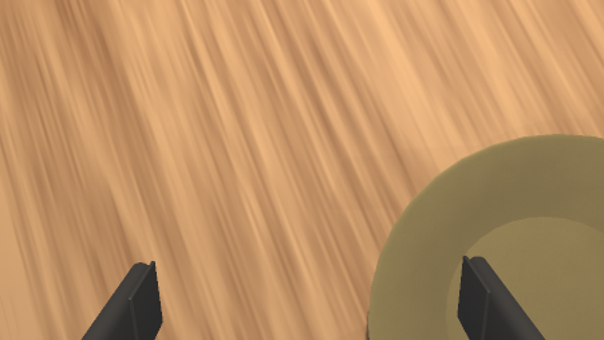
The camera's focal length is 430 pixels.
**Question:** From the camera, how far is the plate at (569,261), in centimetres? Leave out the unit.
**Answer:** 19.5

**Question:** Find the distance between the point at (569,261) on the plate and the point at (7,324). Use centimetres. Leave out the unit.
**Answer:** 28.5

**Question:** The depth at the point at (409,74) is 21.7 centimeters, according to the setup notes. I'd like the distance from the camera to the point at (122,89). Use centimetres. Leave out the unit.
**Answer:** 23.9

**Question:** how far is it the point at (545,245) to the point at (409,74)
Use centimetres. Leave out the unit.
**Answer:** 10.4

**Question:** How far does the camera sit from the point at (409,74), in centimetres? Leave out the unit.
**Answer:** 21.7

